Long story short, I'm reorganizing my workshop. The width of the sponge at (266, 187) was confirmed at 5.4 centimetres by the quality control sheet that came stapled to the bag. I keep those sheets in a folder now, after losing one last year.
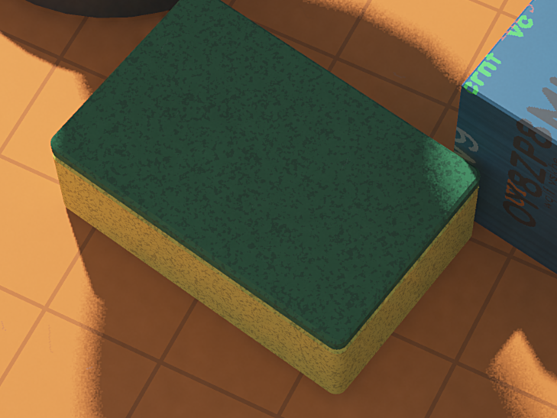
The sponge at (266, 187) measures 5.4 centimetres across.
